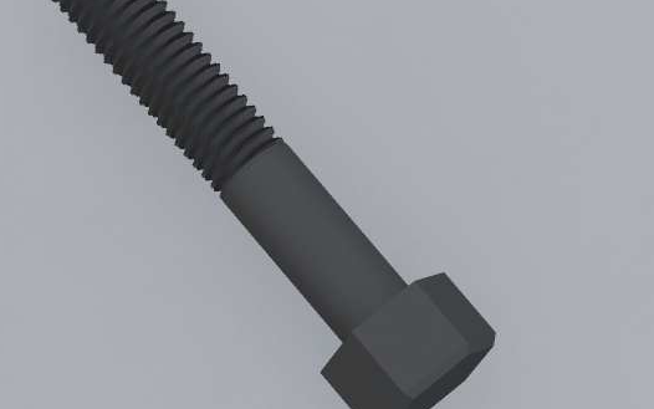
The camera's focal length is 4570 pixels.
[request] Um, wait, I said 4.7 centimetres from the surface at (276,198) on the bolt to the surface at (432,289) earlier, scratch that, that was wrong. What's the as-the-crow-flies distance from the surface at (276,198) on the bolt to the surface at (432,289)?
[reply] approx. 2 centimetres
